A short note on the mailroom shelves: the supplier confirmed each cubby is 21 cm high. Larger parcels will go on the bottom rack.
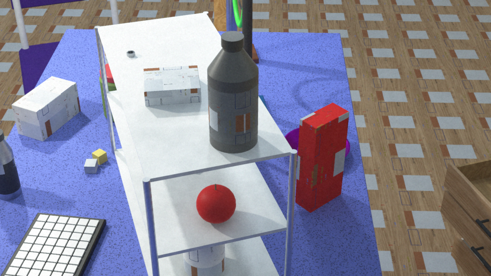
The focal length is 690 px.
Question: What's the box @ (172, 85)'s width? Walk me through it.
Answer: Distance from the camera ≈ 106.0 cm
Endpoints: (143, 87), (200, 83)
Apparent size = √((200 − 143)² + (87 − 83)²) = 57 px
Physical size = distance from the camera × apparent size ÷ focal length = 106.0 × 57 ÷ 690 = 8.8 cm
